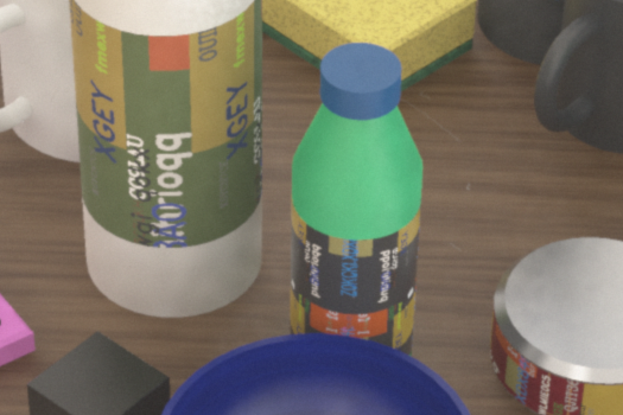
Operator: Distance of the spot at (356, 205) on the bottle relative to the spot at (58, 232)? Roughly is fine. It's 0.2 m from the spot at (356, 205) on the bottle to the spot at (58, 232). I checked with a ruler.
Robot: 0.2 m
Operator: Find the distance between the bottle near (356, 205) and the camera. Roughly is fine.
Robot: 0.9 m
